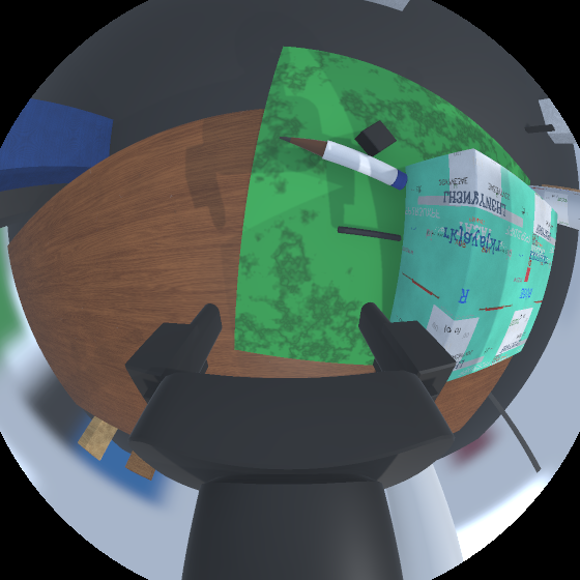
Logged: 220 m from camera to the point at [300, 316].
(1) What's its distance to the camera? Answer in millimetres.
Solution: 220 m can't be right. It looks like about 221mm.
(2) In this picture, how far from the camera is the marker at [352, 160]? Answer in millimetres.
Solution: 143mm
